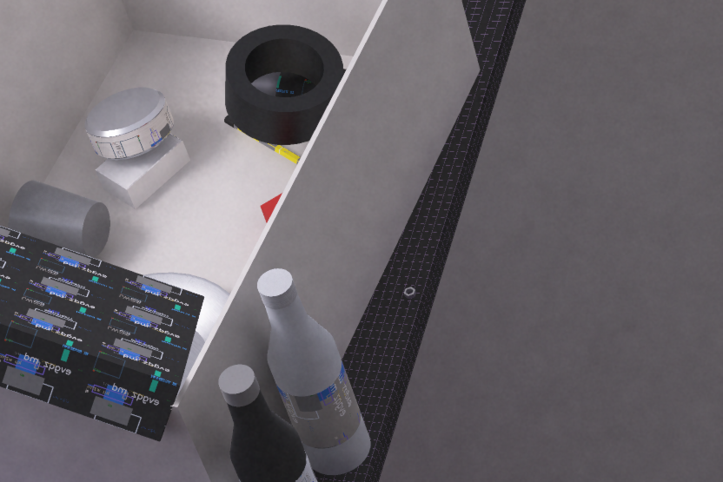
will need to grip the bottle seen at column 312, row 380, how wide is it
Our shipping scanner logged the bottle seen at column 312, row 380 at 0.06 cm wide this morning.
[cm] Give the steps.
0.06 cm can't be right, so I'll go by the picture.
Distance: about 214.7 cm
Endpoints: (276, 383), (340, 358)
Span in pixels = sqrt((340 - 276)^2 + (383 - 358)^2) = 69 px
Focal length: about 2530 px
Physical span = distance * span in pixels / focal length = 214.7 * 69 / 2530 = 5.9 cm
